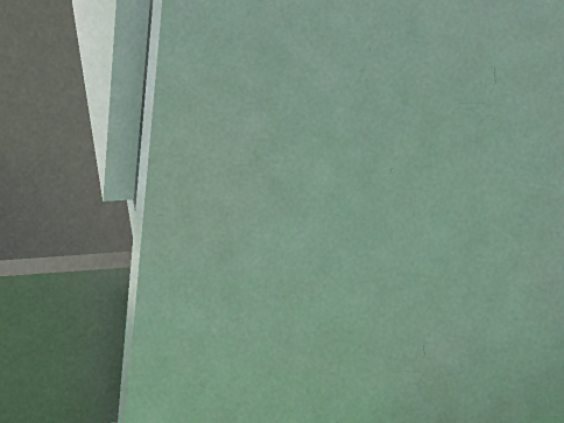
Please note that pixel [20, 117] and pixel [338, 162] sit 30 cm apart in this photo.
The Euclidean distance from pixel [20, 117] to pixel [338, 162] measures 30 cm.
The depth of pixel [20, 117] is 112 cm.
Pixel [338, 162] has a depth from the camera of 86 cm.
